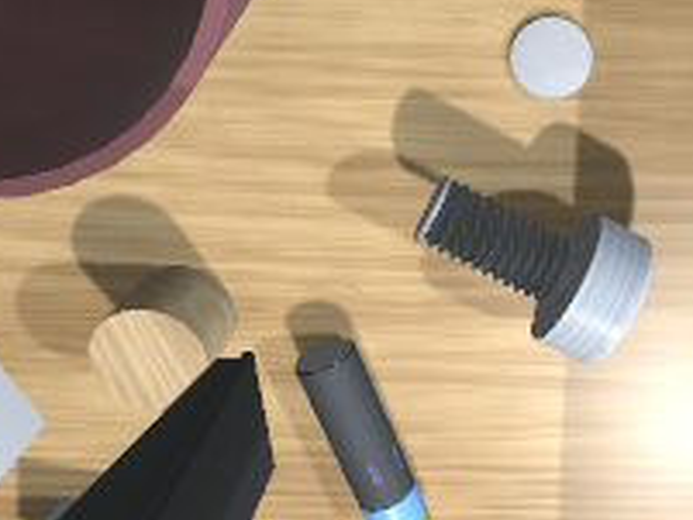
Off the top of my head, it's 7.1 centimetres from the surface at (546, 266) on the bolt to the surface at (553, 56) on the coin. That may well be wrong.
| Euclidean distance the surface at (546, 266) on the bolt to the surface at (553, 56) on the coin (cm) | 5.5 |
